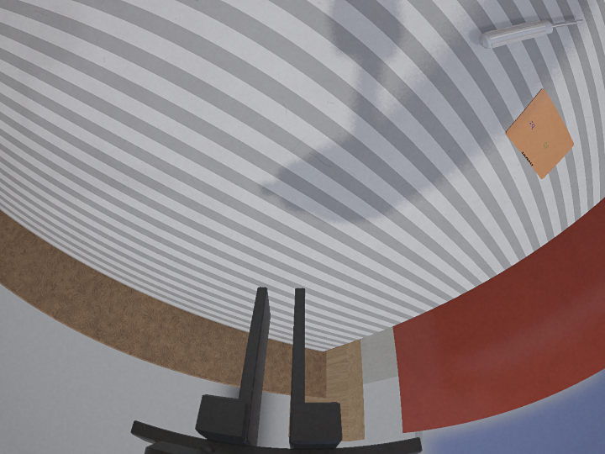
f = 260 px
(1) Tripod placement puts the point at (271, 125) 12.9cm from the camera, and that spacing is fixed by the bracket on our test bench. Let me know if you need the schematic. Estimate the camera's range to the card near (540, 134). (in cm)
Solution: The camera is 11.3cm from the card near (540, 134).
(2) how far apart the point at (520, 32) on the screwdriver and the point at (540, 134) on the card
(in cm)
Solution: 7.4cm
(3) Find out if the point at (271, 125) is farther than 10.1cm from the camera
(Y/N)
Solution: Y
